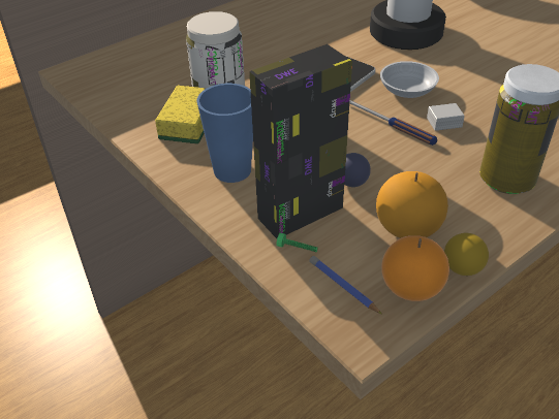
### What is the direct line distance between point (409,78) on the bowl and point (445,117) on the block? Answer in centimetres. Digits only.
12.1

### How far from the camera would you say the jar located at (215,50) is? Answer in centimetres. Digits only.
82.6

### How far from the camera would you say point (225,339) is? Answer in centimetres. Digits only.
139.3

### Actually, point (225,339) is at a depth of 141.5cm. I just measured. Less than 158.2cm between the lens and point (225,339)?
Yes.

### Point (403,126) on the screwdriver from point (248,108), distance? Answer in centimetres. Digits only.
23.4

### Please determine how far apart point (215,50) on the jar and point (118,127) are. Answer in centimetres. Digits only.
16.8

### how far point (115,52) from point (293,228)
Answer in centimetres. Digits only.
49.5

